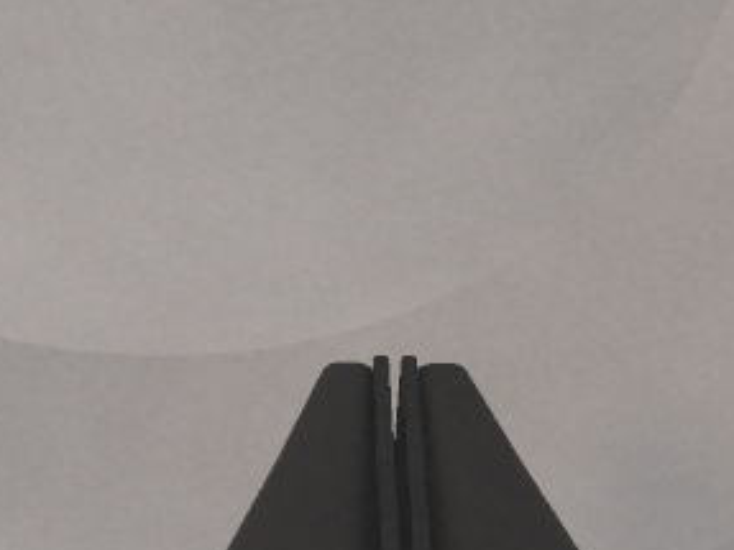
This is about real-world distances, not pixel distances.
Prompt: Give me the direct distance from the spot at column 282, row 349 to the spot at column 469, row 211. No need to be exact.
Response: 3 cm or so.

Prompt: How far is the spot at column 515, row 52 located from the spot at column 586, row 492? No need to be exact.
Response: Just about 5 cm.

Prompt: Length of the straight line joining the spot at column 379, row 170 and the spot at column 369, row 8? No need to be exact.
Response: Just about 2 cm.

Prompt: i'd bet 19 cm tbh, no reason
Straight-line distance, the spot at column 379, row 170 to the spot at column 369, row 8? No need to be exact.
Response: Estimated: 2 cm.

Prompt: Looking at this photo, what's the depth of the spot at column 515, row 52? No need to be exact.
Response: 13 cm or so.

